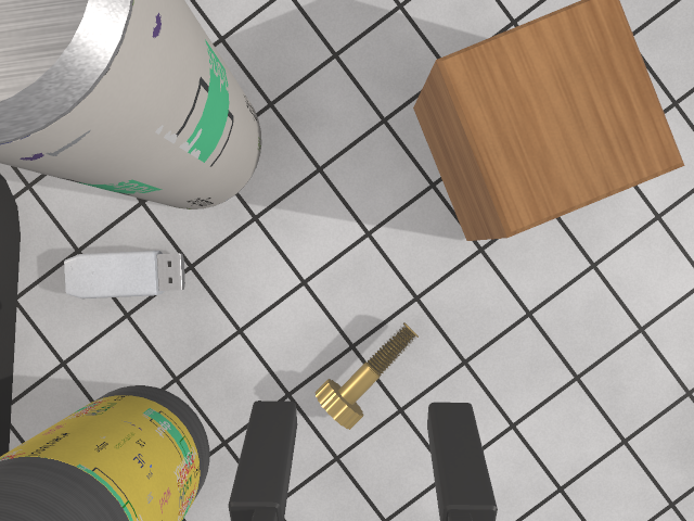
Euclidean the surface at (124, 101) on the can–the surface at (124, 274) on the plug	123 mm
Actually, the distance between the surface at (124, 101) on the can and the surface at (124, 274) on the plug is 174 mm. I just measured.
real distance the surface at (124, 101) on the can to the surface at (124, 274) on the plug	174 mm
